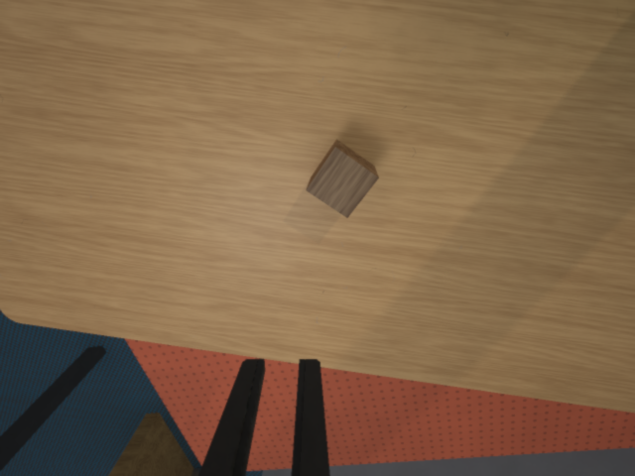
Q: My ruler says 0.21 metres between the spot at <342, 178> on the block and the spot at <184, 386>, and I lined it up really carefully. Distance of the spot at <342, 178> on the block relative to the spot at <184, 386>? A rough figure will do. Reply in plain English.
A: Between the spot at <342, 178> on the block and the spot at <184, 386>, the distance is 0.21 metres.
